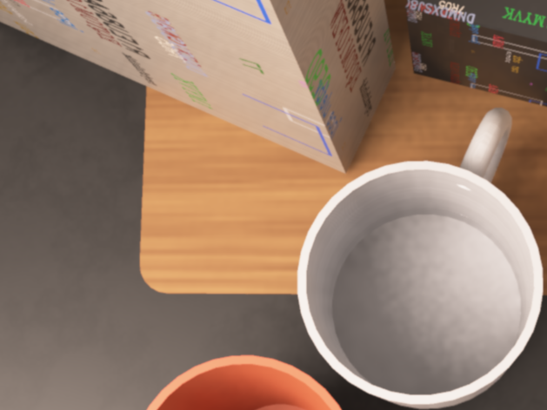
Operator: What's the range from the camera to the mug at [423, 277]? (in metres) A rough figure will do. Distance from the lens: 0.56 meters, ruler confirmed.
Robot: 0.56 meters
